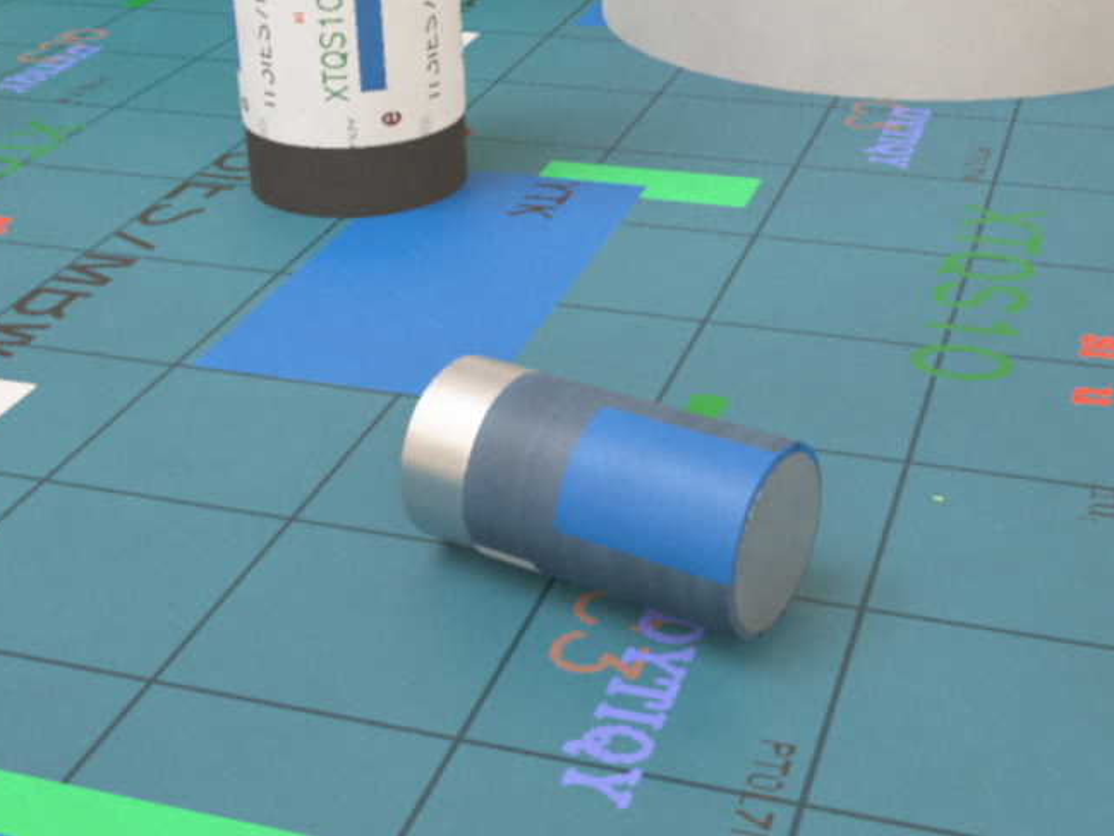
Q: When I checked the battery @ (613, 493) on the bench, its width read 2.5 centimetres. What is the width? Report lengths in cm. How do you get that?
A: True size = 2.5 cm, as given
There's nothing to calculate: the width is 2.5 cm.
